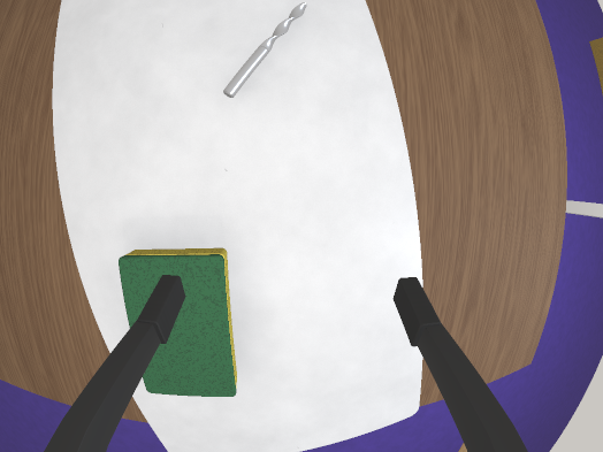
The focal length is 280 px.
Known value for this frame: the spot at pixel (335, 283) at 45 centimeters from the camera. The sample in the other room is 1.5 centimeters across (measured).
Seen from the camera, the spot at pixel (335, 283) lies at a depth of 45 centimeters.
